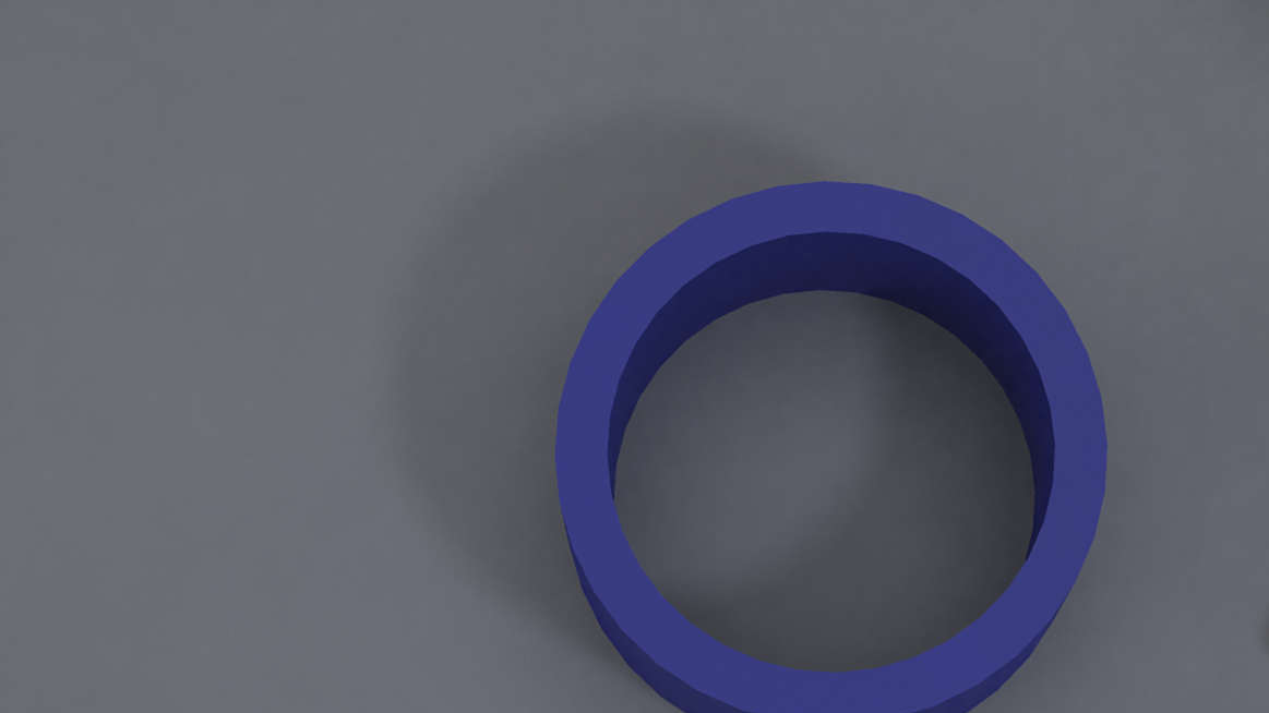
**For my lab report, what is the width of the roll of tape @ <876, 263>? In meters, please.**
around 0.094 m

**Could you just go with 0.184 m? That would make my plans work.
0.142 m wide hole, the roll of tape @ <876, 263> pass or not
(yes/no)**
yes

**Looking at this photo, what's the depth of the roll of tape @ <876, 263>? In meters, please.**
around 0.758 m

